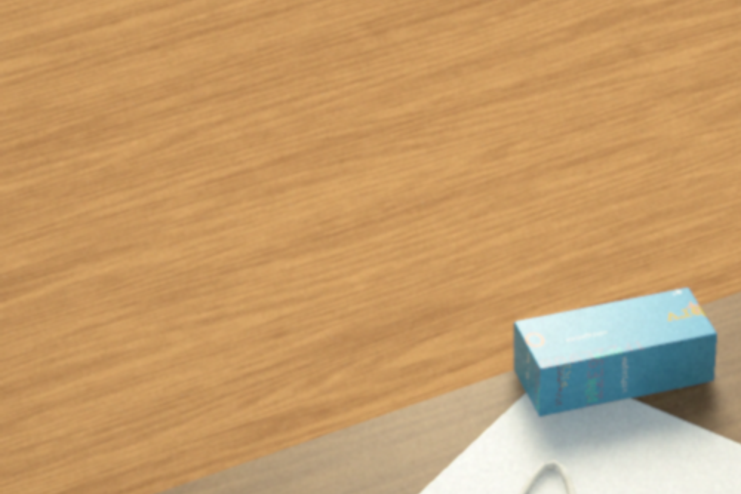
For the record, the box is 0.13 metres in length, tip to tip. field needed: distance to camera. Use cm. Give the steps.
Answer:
Actual size ≈ 13.0 cm (your figure)
Endpoints: (515, 371), (714, 331)
Size in the image = √((714 − 515)² + (371 − 331)²) = 203 px
Focal length ≈ 3300 px
Distance = focal length × actual size ÷ size in the image = 3300 × 13.0 ÷ 203 = 211.3 cm
